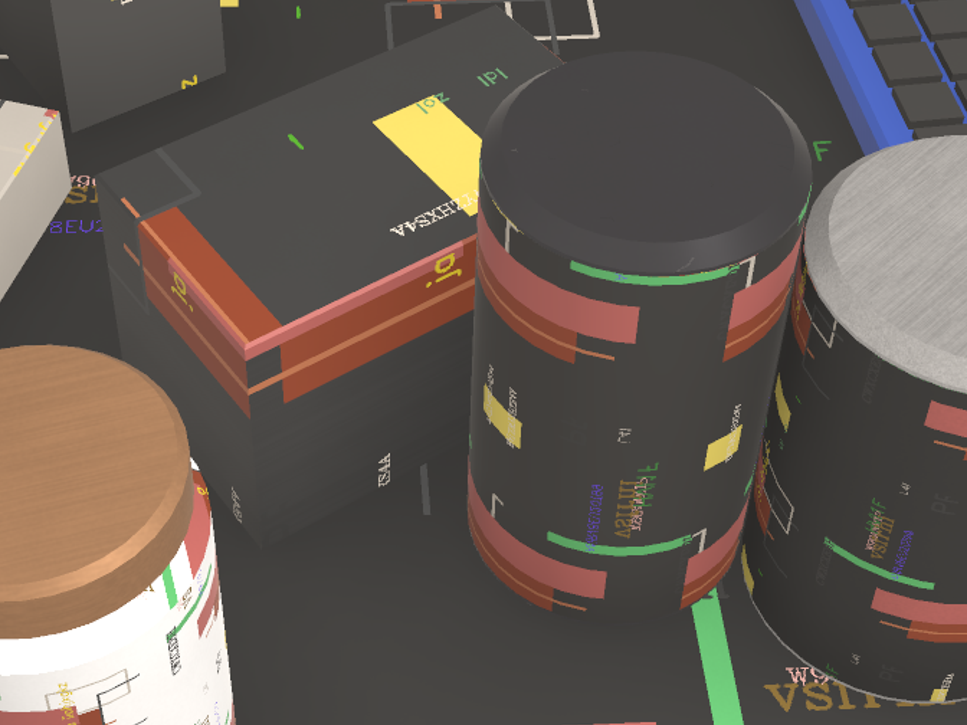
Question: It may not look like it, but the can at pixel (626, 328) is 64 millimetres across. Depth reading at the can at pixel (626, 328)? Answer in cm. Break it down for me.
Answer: Actual size ≈ 6.4 cm (from the question)
Edges: (473, 307), (775, 368)
Size in the image = sqrt((775 - 473)^2 + (368 - 307)^2) = 308 px
Focal length ≈ 1940 px
Depth = focal length * actual size / size in the image = 1940 * 6.4 / 308 = 40.3 cm
